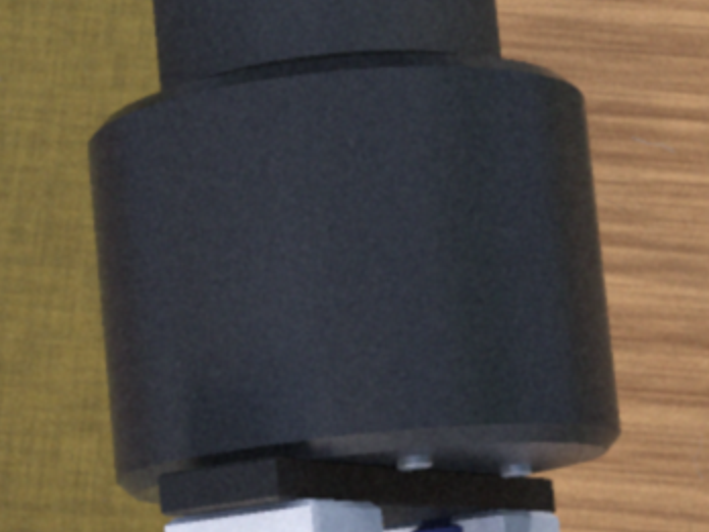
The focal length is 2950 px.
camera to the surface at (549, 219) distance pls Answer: It's roughly 42.7 cm from the lens.
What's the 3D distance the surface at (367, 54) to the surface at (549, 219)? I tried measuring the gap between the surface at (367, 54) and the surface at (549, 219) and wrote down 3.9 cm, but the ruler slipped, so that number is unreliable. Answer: Somewhere around 3.6 cm.
